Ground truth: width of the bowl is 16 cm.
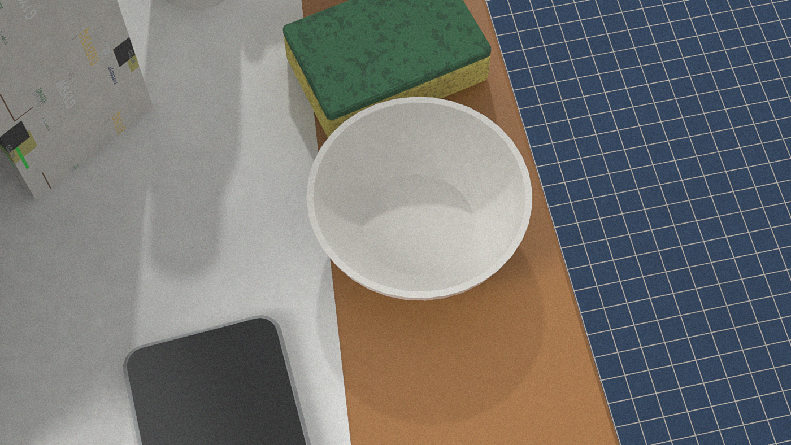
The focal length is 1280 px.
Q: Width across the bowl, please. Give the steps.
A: Real size = 16.0 cm (your figure)
So the width is 16.0 cm.
